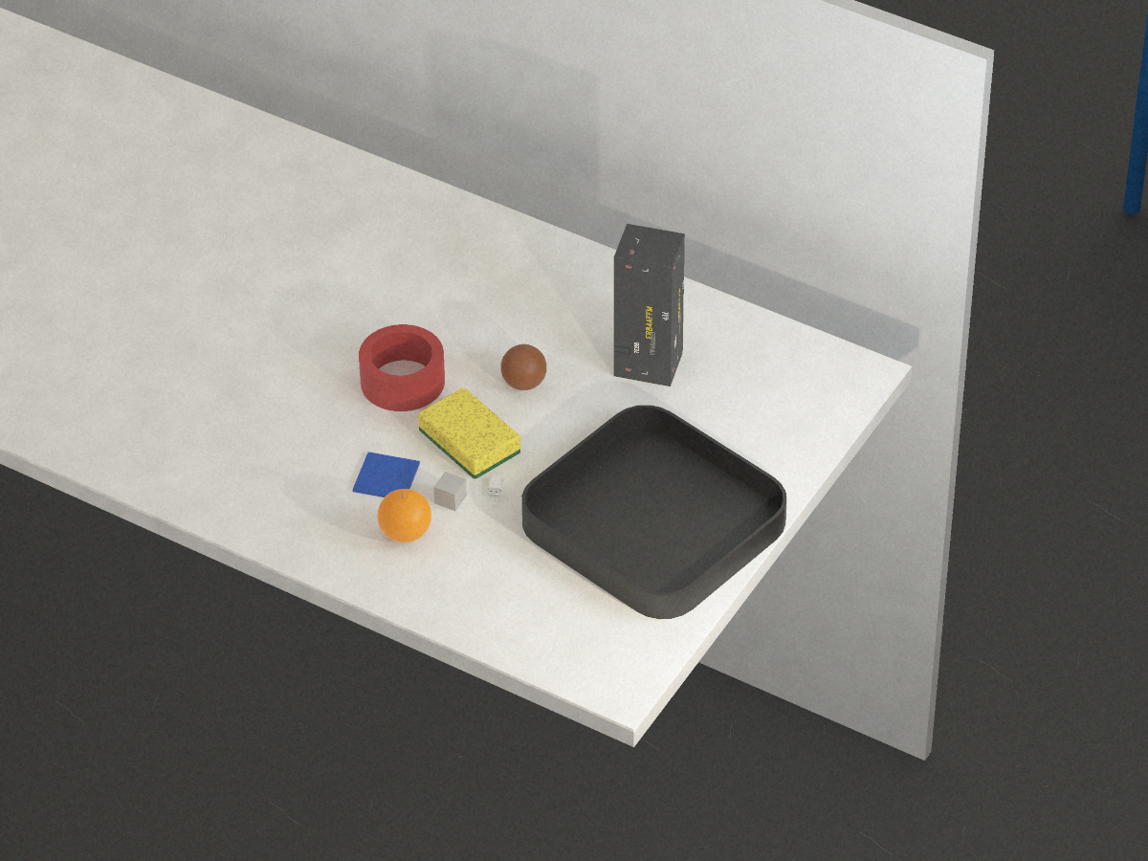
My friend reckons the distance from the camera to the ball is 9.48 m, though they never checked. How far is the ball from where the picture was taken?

around 4.65 m

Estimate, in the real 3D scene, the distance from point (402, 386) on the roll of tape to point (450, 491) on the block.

around 0.17 m

